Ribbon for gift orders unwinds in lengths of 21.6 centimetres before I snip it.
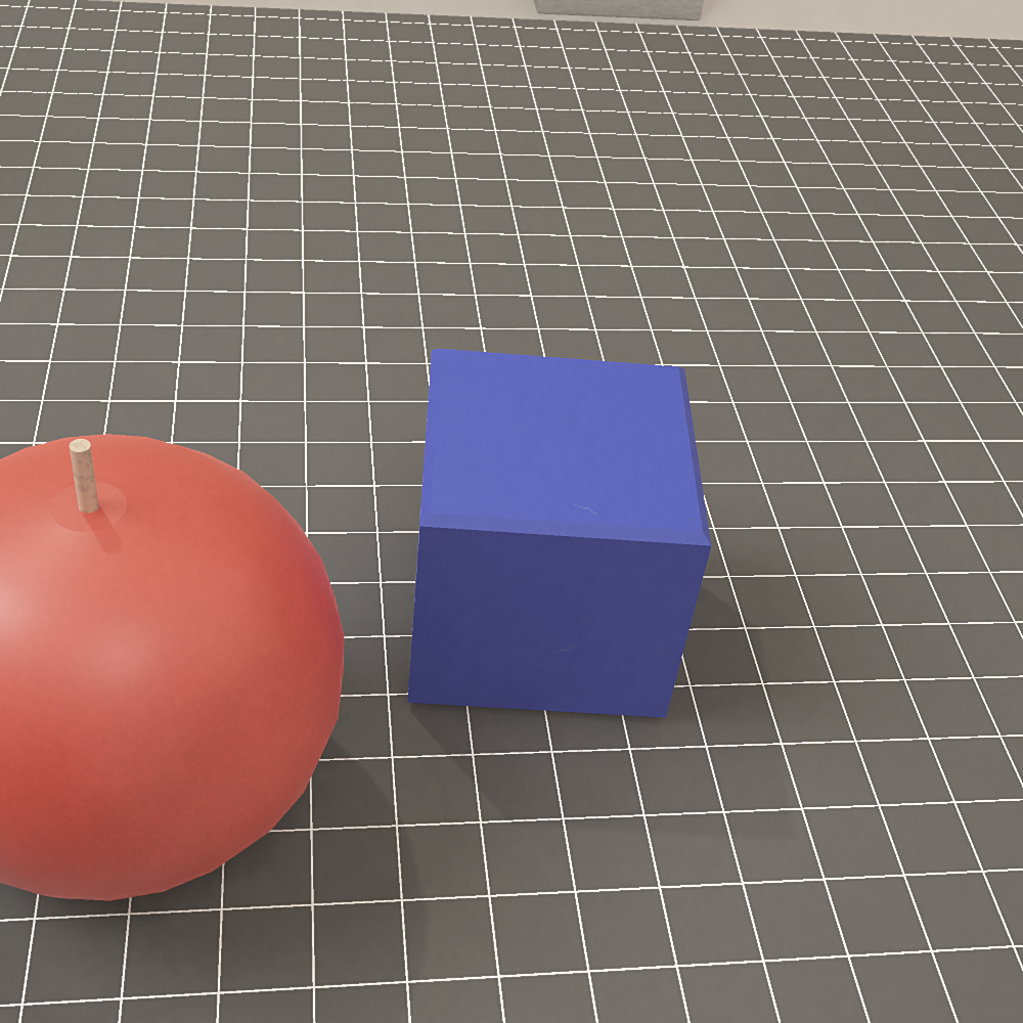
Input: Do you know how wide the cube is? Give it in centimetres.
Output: My estimate is 4.3 centimetres.
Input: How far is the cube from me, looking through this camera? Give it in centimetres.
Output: Looks like 21 centimetres.
